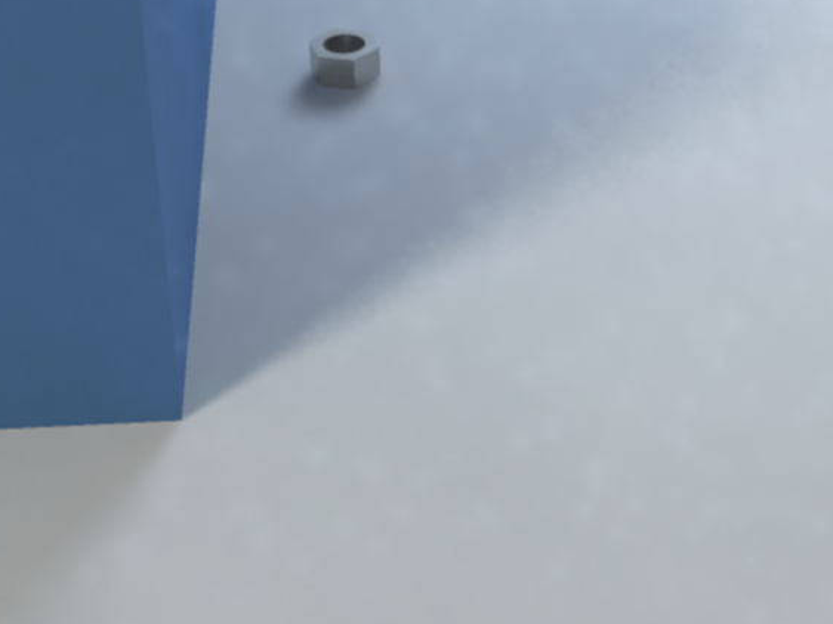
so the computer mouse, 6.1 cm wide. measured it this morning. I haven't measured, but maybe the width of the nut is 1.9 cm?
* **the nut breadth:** 1.4 cm
